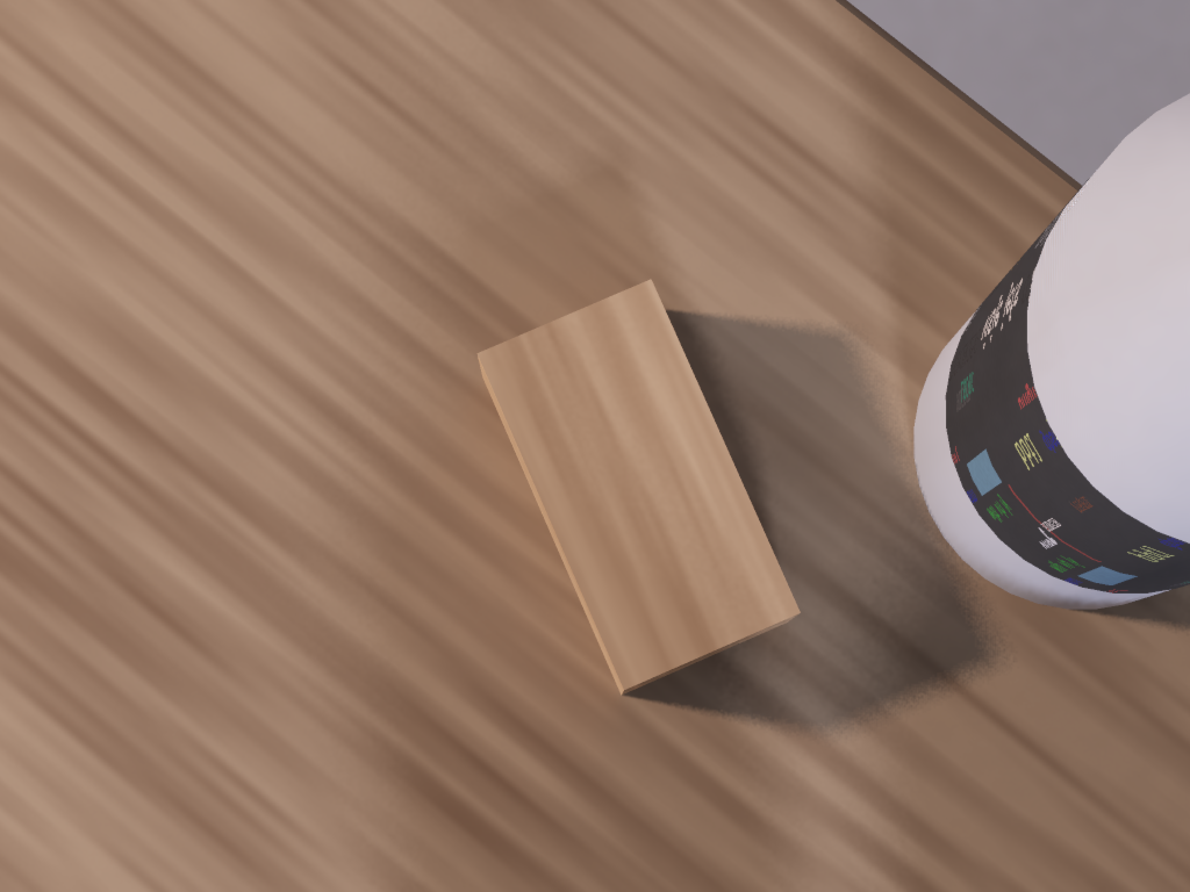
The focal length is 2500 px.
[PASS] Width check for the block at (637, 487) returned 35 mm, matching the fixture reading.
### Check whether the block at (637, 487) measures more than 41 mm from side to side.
No

